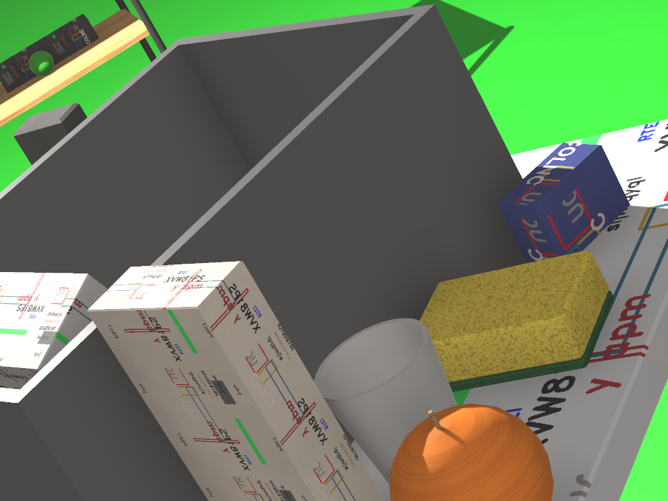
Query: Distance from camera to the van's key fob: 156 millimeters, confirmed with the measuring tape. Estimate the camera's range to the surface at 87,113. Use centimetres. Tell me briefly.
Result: Approximately 449 centimeters.
